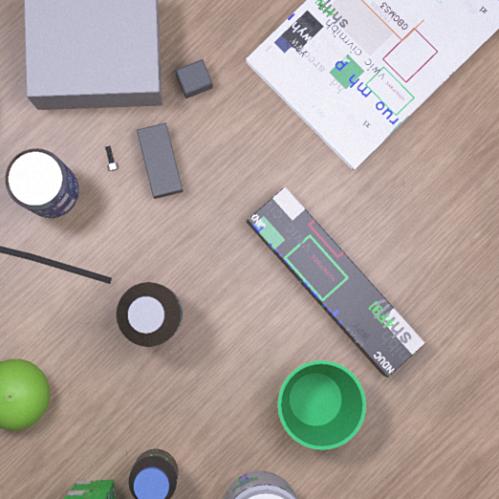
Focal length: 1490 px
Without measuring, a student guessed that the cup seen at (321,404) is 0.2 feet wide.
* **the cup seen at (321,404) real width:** 0.3 feet
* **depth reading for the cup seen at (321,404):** 4.5 feet
